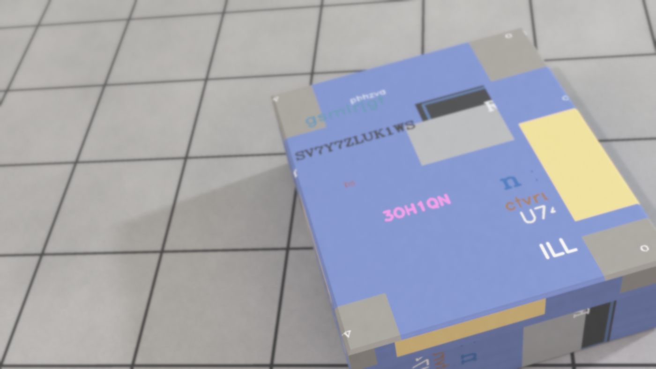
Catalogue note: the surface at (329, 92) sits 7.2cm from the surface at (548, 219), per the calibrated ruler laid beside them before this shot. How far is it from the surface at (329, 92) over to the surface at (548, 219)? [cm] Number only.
7.2
